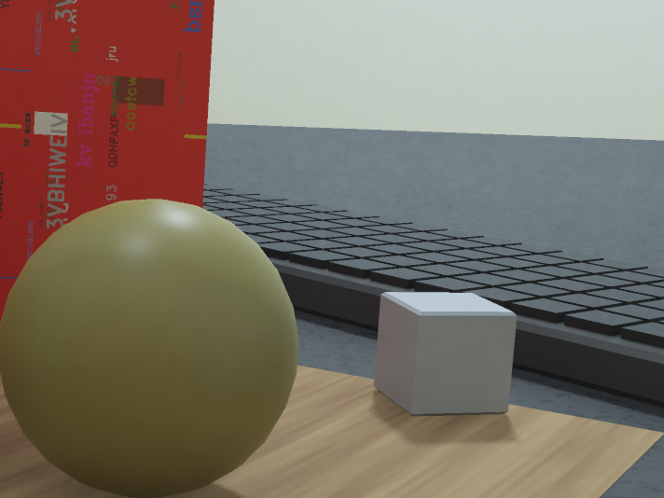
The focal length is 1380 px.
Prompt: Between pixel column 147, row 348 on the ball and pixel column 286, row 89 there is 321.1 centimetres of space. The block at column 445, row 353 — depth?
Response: 33.6 centimetres

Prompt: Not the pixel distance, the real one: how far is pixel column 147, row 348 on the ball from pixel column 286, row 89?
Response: 321.1 centimetres

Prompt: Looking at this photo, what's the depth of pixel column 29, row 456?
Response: 28.5 centimetres

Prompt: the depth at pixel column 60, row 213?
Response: 36.5 centimetres

